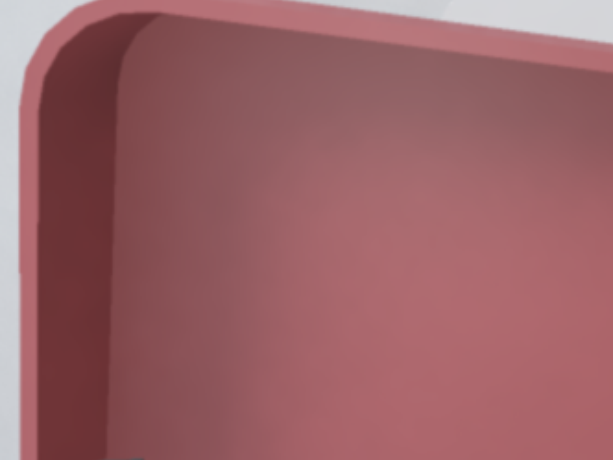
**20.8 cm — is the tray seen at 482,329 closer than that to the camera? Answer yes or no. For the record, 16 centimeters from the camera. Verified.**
Yes

